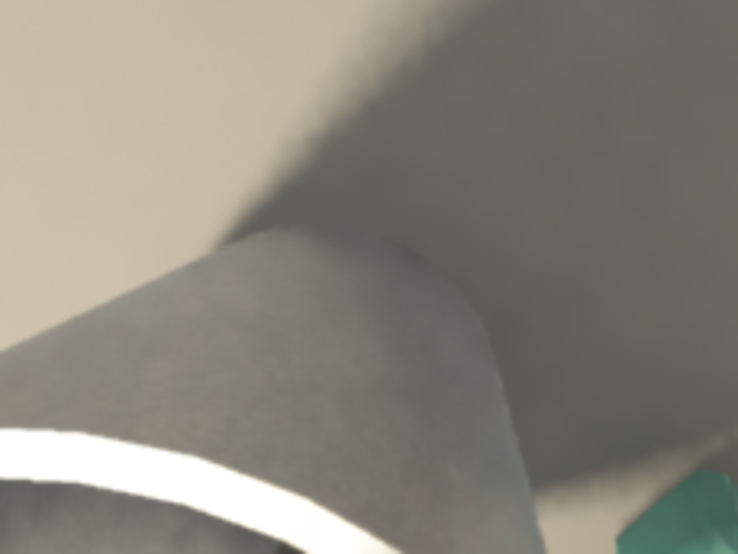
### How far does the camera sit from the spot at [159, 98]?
The spot at [159, 98] sits about 135mm away.

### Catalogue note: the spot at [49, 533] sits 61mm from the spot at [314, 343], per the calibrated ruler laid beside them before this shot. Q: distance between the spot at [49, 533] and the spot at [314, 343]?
That's given as 61mm.

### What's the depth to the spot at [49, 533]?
126mm from the camera.

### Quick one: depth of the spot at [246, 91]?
It's 133mm away.

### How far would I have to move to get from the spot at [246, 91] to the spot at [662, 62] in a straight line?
It comes to 60mm.

